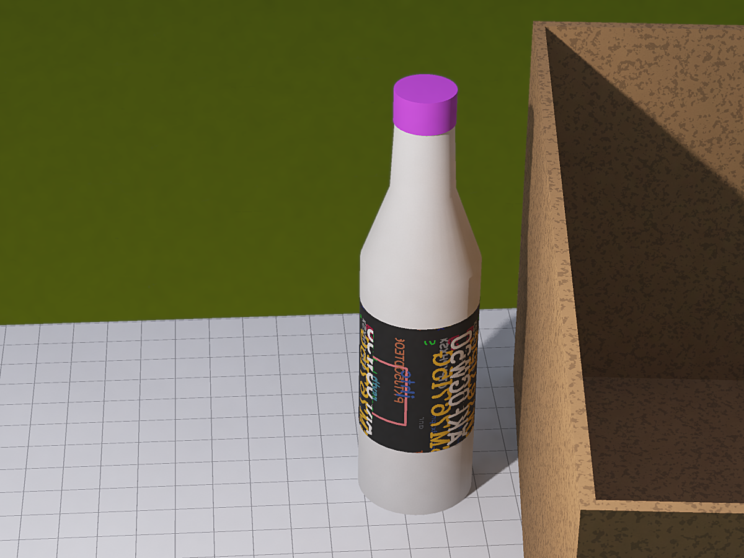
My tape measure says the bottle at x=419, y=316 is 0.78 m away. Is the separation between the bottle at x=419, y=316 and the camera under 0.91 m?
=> yes
